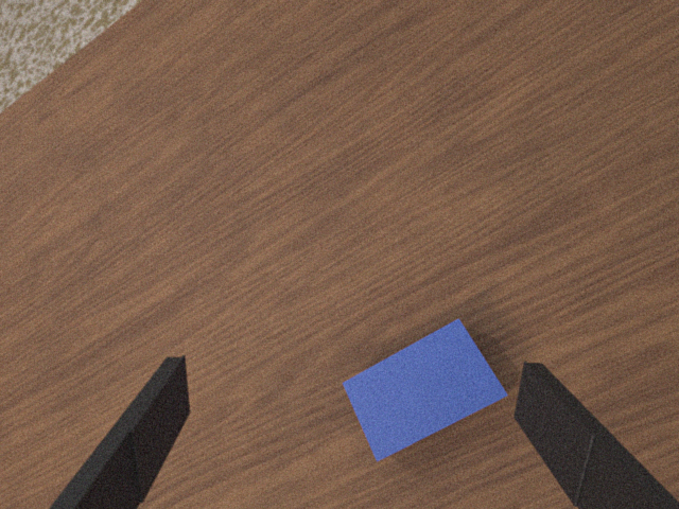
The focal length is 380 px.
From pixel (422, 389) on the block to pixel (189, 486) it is 191 mm.
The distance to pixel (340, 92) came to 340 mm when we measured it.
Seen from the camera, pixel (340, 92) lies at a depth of 340 mm.
